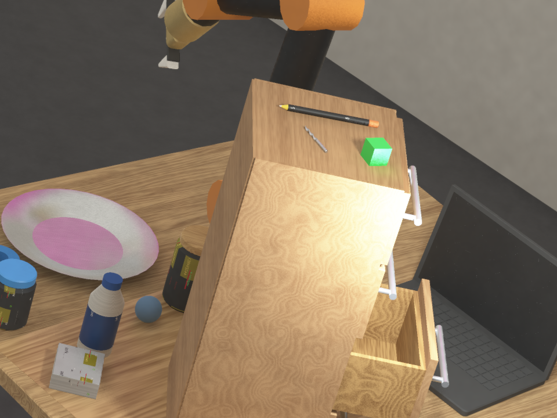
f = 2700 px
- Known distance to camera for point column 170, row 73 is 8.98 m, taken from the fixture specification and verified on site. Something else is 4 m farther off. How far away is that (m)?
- It works out to 12.98 m.
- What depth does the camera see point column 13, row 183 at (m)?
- Depth: 8.14 m.
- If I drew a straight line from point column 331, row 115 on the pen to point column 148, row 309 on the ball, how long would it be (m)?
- It comes to 0.71 m.
